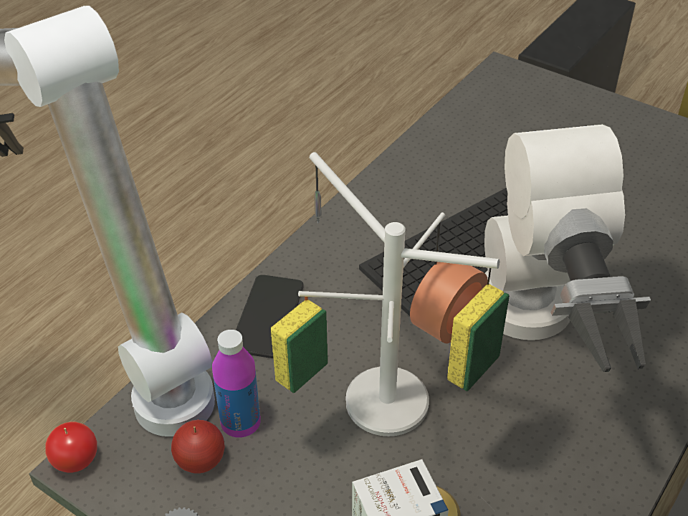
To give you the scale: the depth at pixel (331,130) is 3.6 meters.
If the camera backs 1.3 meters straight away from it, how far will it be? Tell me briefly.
That would be 4.9 meters.

